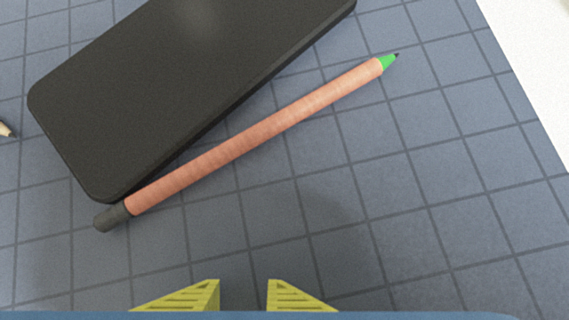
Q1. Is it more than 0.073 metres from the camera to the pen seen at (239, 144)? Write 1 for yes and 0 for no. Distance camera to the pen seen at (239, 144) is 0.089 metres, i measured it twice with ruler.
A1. 1

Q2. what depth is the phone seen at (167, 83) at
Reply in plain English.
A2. The phone seen at (167, 83) sits 0.096 metres from the camera.

